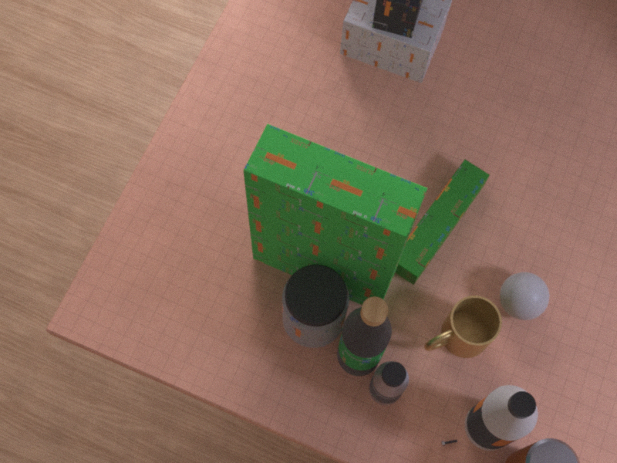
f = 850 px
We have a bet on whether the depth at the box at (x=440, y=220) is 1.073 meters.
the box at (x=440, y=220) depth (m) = 1.204
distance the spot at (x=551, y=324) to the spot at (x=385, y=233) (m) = 0.392
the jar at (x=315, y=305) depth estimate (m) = 1.067
